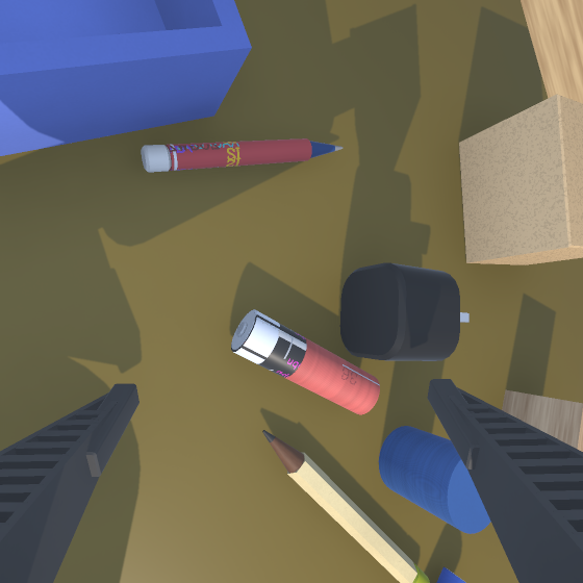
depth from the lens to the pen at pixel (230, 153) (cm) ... 15.1
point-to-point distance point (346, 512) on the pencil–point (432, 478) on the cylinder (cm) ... 3.9
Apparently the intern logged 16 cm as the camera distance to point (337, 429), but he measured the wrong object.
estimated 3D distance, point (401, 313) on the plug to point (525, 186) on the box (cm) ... 10.5
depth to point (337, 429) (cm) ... 17.5
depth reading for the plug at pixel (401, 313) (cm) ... 14.3
